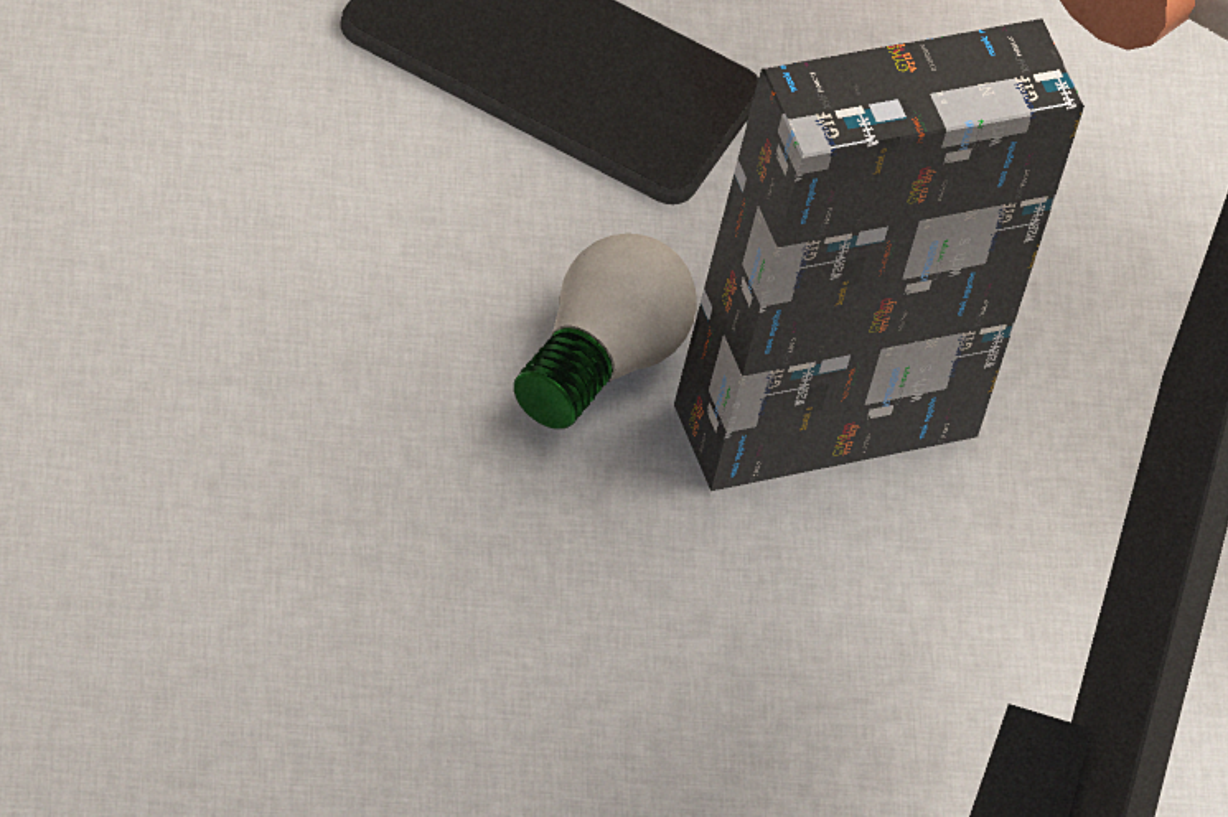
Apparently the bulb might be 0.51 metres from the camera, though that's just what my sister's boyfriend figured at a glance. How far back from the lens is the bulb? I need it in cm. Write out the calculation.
True size ≈ 3.9 cm
Opposite edges: (558, 311), (658, 361)
Size in pixels = √((658 − 558)² + (361 − 311)²) = 112 px
Focal length ≈ 6610 px
Depth = focal length × true size / size in pixels = 6610 × 3.9 / 112 = 230.2 cm
